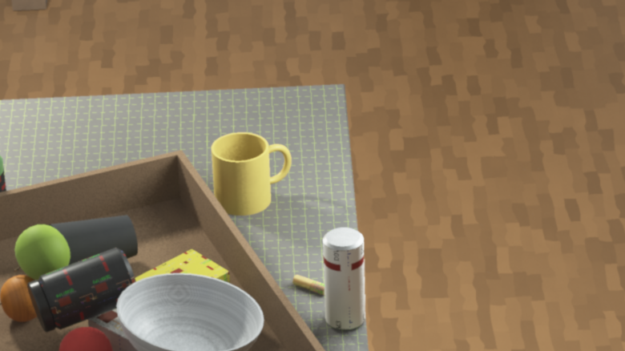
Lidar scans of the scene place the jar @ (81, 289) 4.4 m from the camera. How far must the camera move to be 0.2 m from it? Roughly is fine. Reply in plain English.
That would be 4.2 m.
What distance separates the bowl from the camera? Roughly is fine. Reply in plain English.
It's 4.4 m away.
